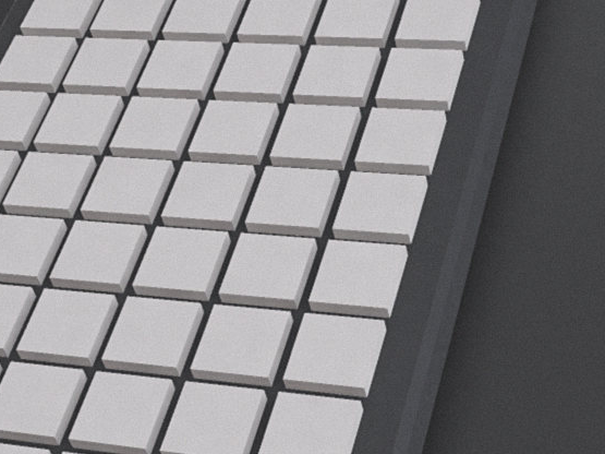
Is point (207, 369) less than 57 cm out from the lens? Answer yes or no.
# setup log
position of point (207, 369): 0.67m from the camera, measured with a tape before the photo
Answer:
No.
